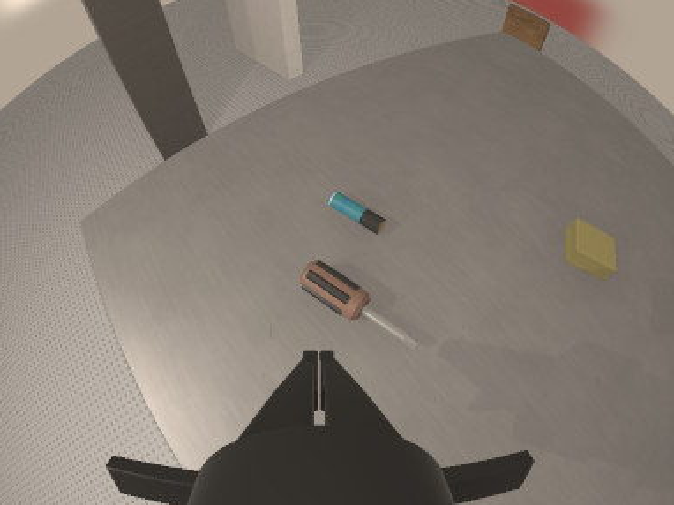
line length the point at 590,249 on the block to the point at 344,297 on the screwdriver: 23.2 centimetres
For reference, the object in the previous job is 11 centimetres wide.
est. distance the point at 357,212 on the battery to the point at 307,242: 4.7 centimetres
